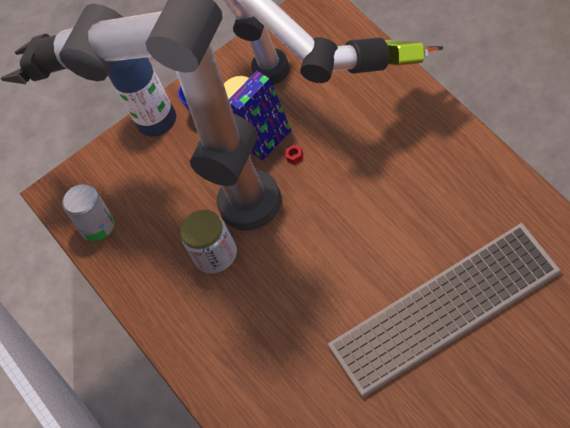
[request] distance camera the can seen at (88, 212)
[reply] about 3.05 m
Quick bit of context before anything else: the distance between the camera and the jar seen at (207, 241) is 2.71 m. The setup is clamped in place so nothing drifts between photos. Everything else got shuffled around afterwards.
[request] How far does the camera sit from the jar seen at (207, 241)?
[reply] 2.71 m
